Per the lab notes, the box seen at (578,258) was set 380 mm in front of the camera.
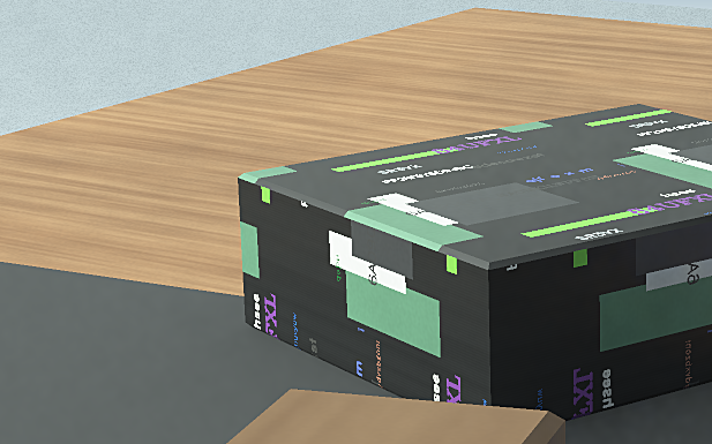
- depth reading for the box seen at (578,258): 380 mm.
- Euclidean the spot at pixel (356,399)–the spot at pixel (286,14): 6215 mm.
